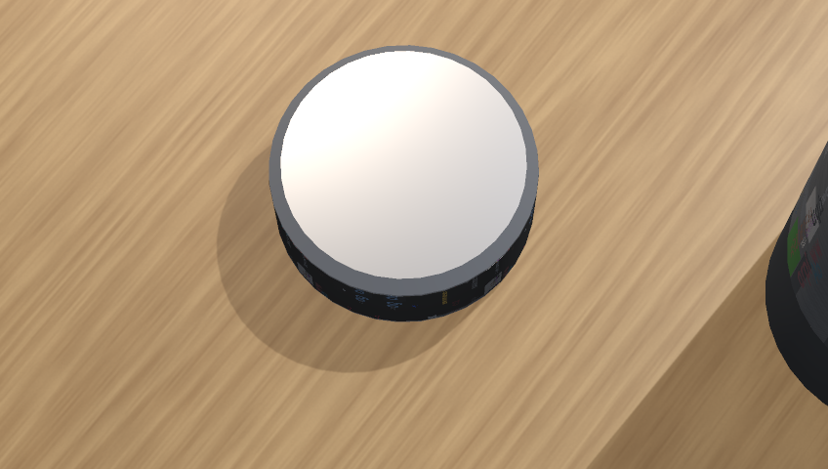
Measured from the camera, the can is 58.5 cm away.
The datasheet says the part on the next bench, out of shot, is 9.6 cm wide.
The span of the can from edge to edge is 8.4 cm.
